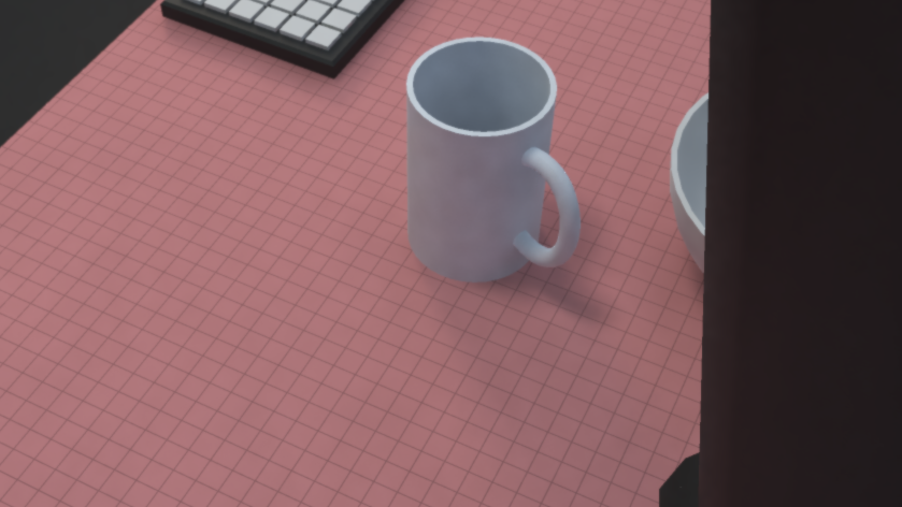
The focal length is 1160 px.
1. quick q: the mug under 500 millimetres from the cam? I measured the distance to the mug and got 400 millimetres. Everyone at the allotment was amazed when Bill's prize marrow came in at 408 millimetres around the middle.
yes
